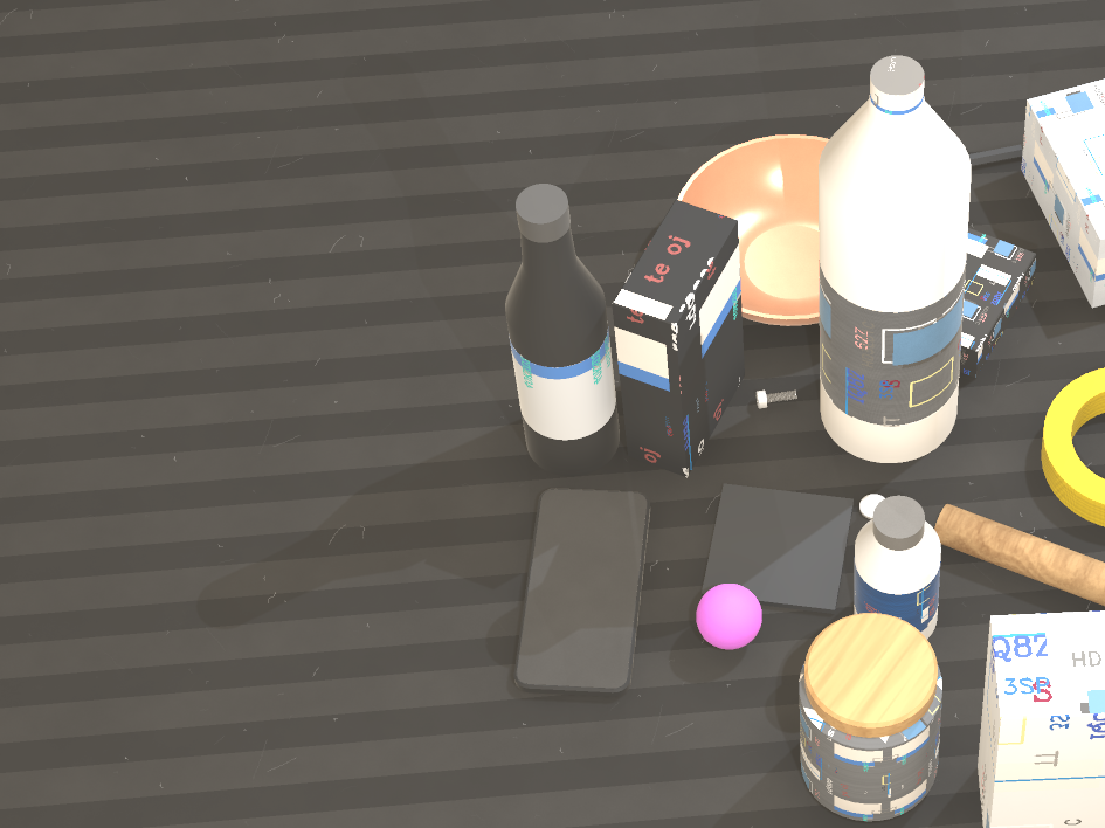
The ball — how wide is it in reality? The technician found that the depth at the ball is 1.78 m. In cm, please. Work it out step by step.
Depth = 178.0 cm, as given
Edges: (696, 616), (761, 616)
Span in pixels = 761 - 696 = 65 px
Focal length ~ 2800 px
Actual span = depth * span in pixels / focal length = 178.0 * 65 / 2800 = 4.1 cm
